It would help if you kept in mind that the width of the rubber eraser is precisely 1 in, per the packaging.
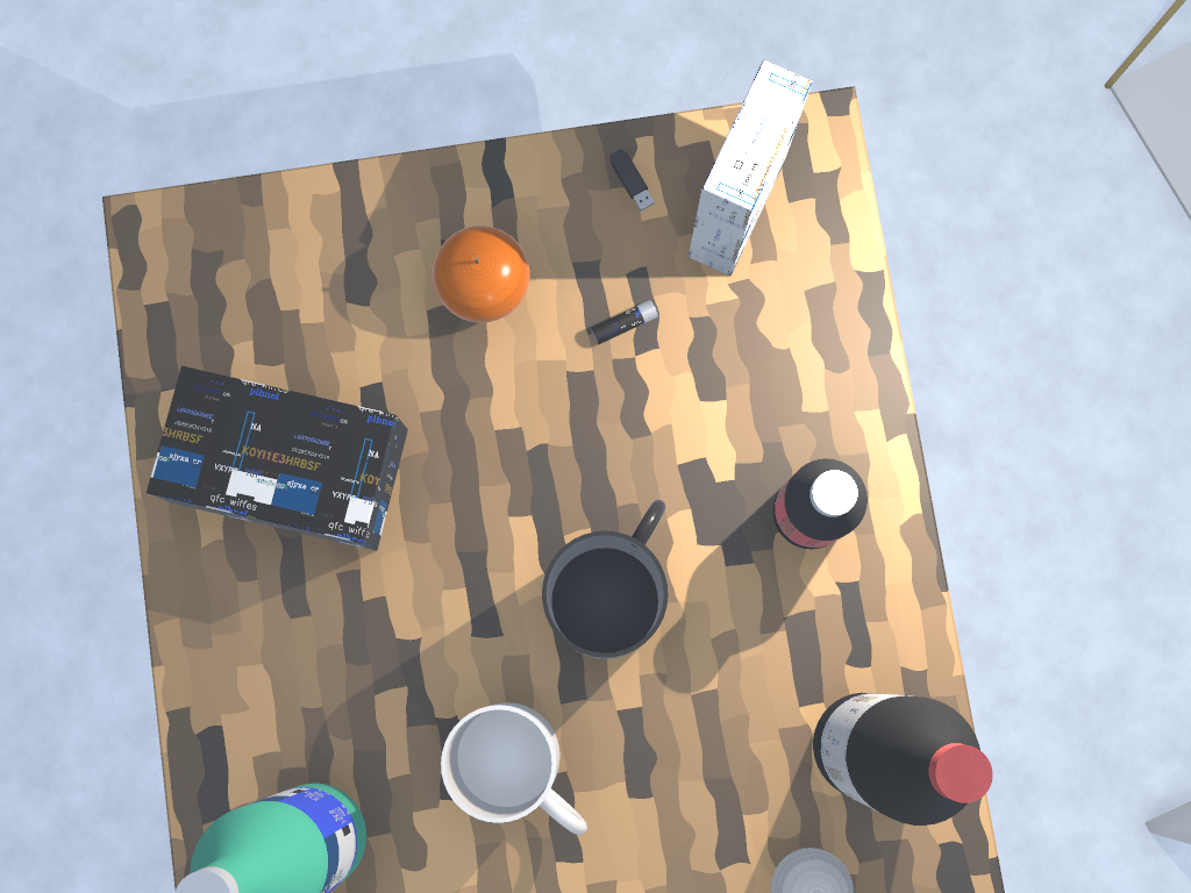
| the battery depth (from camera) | 44 in. |
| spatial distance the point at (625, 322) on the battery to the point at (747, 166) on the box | 7 in. |
